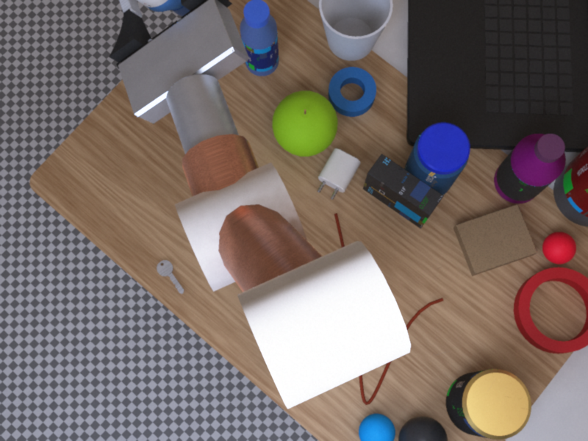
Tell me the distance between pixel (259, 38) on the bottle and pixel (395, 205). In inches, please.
10.3
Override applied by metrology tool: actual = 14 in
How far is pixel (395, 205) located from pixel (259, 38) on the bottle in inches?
14
